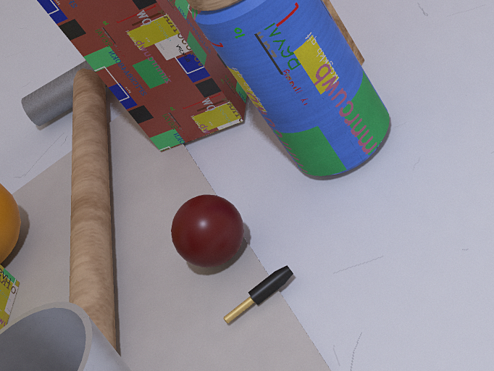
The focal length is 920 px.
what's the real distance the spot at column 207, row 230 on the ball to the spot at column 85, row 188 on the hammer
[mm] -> 141
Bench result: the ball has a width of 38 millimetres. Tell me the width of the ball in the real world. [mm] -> 38
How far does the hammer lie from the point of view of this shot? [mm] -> 581
